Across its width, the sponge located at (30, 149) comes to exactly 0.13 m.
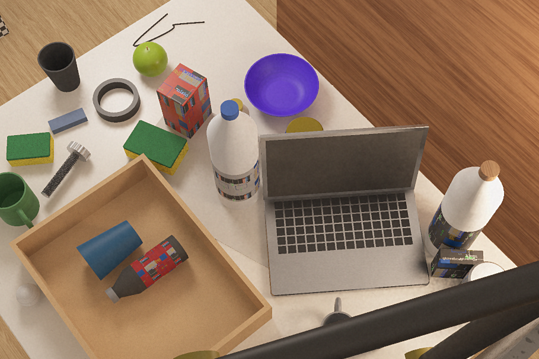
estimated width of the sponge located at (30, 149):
0.13 m
